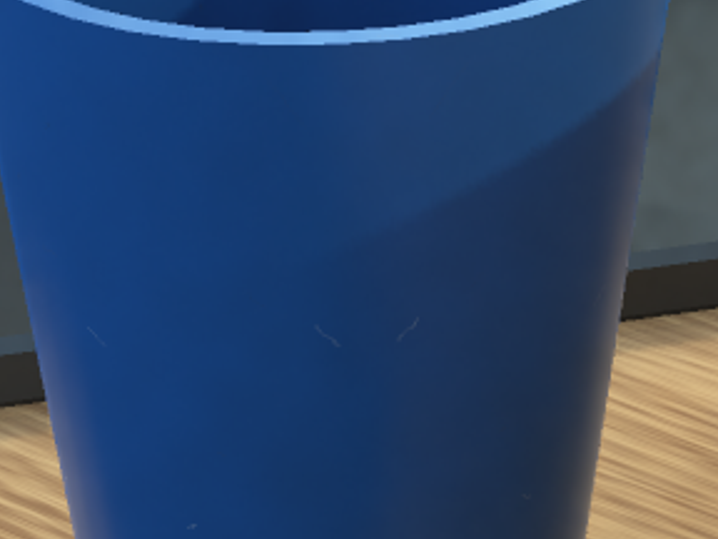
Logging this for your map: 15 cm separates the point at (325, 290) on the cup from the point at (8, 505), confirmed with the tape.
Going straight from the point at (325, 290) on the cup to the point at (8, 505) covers 15 cm.
